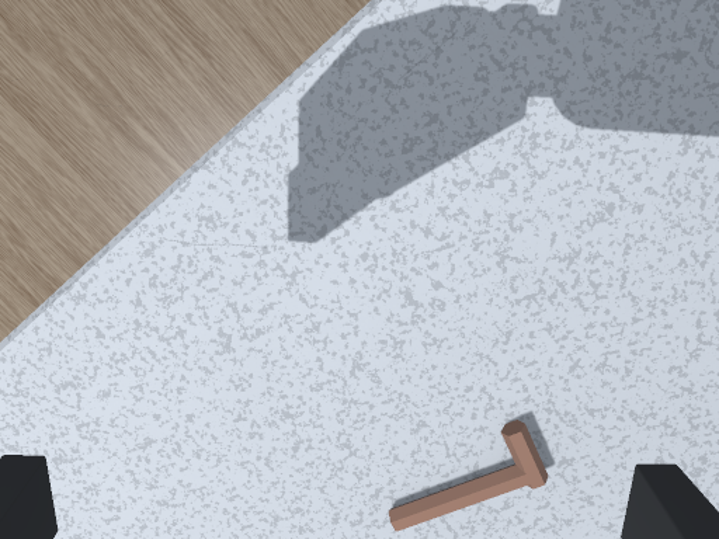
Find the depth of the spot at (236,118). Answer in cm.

92

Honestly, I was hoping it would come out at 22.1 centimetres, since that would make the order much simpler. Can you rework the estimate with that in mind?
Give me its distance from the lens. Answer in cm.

92

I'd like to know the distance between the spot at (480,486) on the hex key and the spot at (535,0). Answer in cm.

13.2

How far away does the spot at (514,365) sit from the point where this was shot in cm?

18.5

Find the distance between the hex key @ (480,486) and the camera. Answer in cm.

19.2

